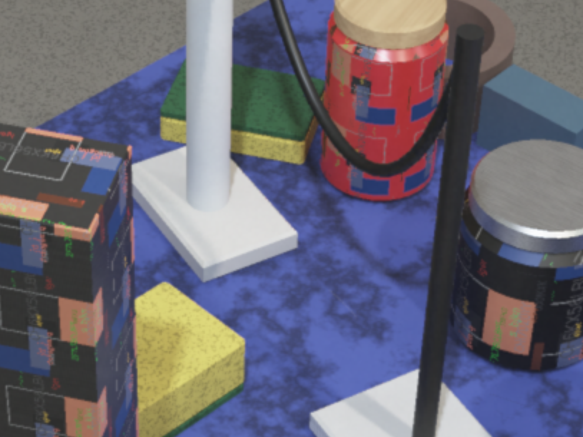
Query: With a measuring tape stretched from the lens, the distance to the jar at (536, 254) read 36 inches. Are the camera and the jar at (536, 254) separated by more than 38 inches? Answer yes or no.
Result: no
